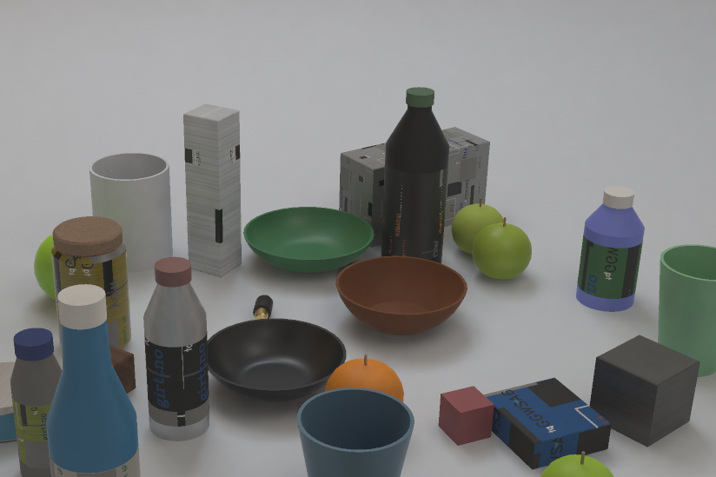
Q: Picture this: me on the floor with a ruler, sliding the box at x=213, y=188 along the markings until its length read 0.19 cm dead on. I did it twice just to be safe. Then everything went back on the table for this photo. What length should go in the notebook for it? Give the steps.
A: 0.19 cm can't be right, so I'll go by the picture.
Distance from the camera ≈ 127.9 cm
Endpoints: (211, 105), (213, 274)
Size in pixels = √((213 − 211)² + (274 − 105)²) = 169 px
Focal length ≈ 1190 px
Physical size = distance from the camera × size in pixels / focal length = 127.9 × 169 / 1190 = 18.2 cm
